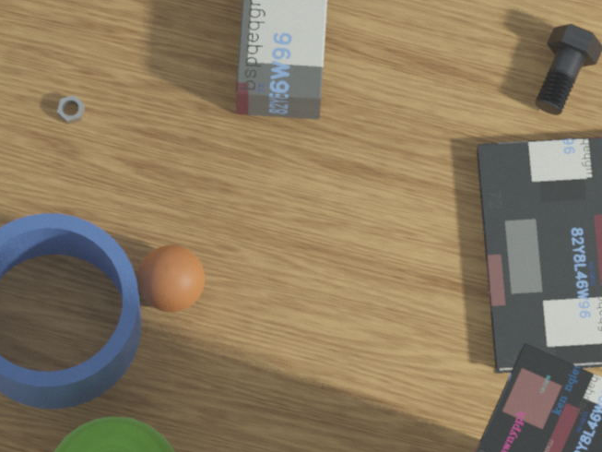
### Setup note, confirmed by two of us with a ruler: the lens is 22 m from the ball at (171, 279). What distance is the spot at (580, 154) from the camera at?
About 1.65 m.

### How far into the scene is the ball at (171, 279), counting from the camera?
Roughly 1.61 m. The 22 m figure must have the wrong number or unit.

